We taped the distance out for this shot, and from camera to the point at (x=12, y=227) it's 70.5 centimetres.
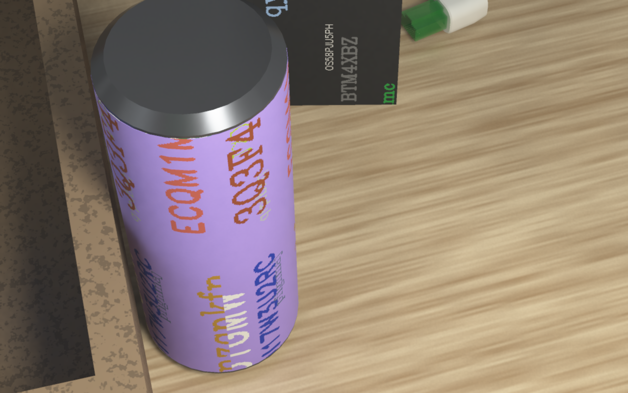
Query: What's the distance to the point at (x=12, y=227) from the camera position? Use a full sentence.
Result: The point at (x=12, y=227) has a depth from the camera of 70.5 centimetres.
